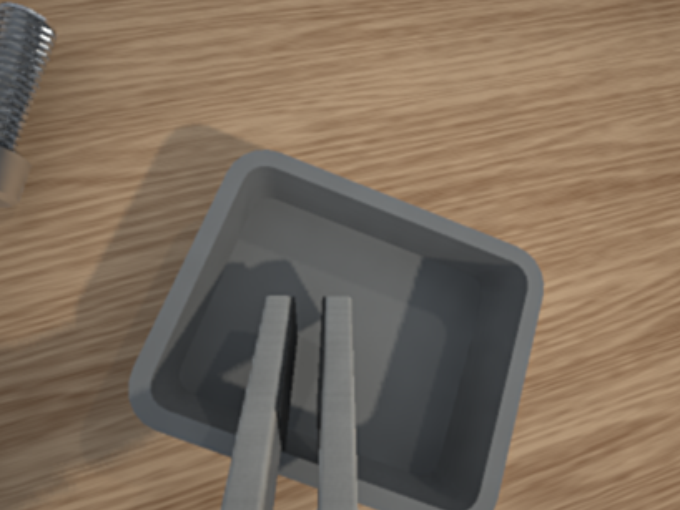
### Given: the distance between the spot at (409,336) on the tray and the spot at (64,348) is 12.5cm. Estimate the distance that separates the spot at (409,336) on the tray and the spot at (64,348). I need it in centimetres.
12.5cm.

